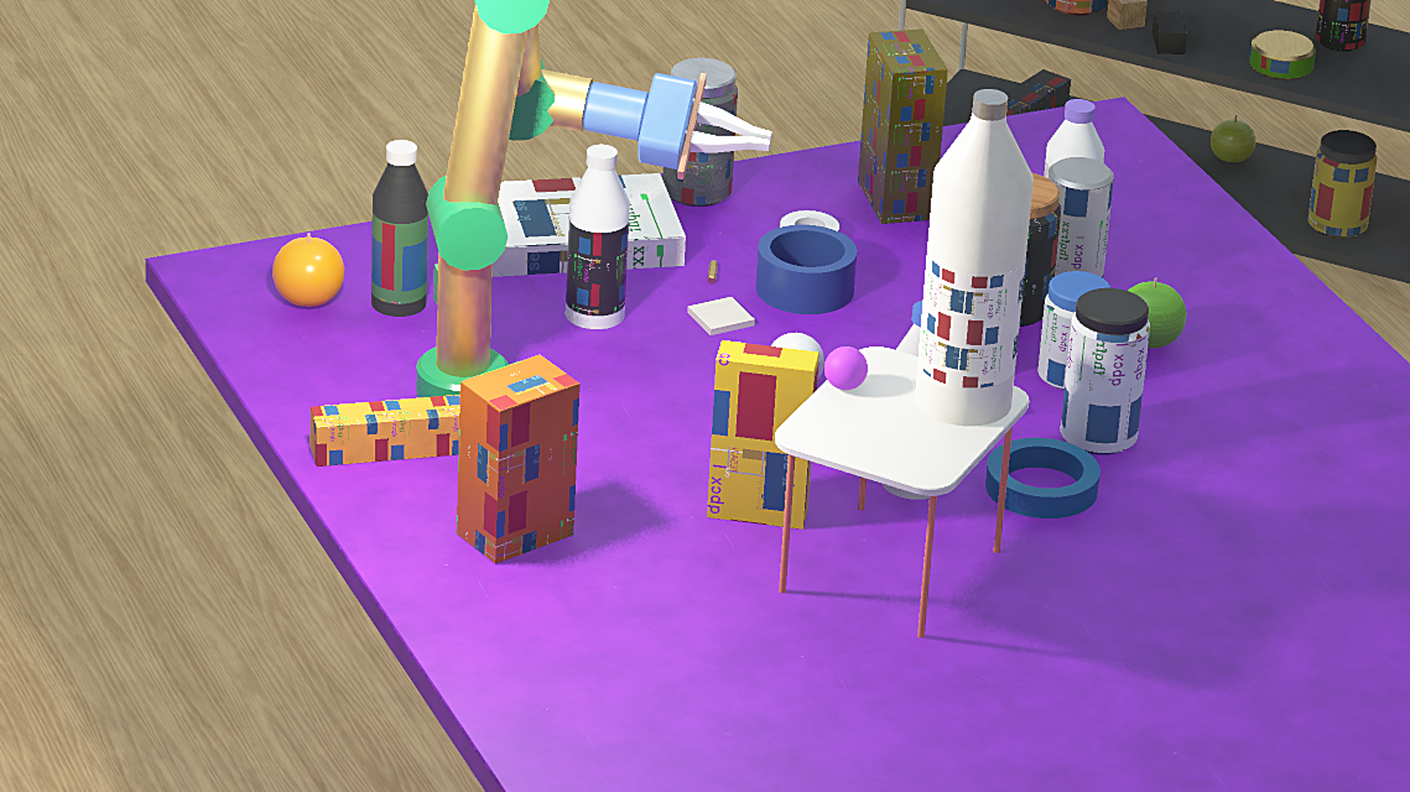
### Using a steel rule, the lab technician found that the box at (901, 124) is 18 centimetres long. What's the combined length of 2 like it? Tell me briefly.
That comes to 36 centimetres.

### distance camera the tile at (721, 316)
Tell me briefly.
Along the camera's viewing axis, the tile at (721, 316) is 437 centimetres out.

